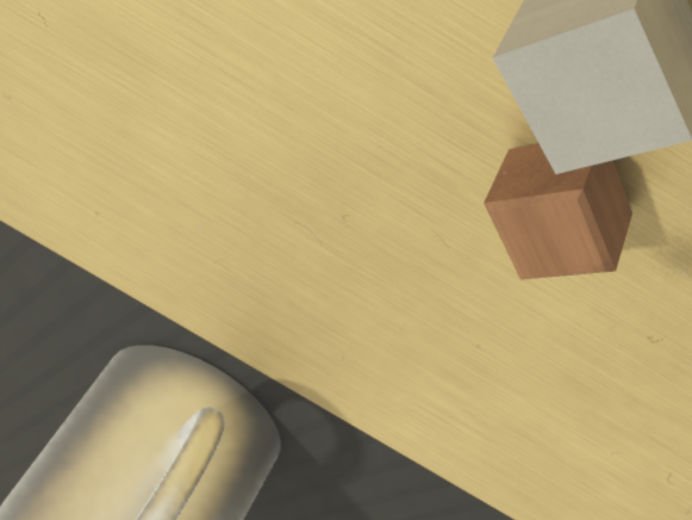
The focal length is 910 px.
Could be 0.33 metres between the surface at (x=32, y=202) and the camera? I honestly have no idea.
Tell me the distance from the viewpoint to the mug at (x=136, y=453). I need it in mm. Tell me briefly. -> Estimated at 309 millimeters.
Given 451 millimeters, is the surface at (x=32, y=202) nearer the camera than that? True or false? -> true
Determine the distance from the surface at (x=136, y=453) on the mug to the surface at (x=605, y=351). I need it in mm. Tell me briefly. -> It comes to 159 millimeters.
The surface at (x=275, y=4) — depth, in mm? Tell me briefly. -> Approximately 214 millimeters.
